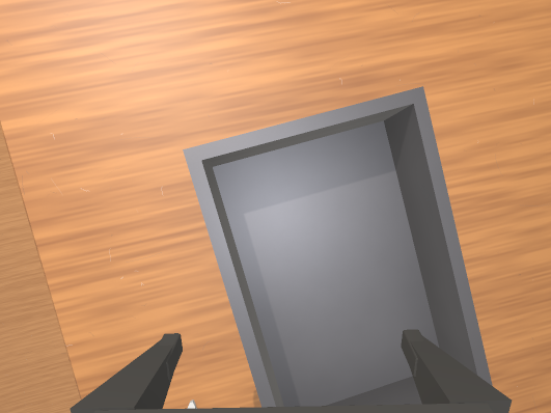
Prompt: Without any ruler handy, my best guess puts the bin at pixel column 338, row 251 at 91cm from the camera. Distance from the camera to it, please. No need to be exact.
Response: About 25cm.

